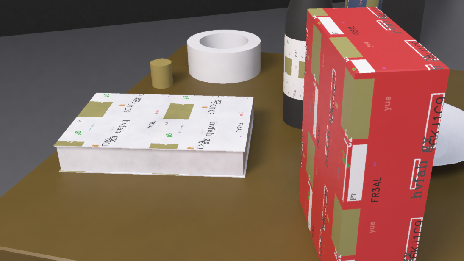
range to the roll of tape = 0.781 m
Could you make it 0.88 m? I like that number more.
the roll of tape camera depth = 0.781 m
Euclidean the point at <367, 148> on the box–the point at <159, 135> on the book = 0.299 m
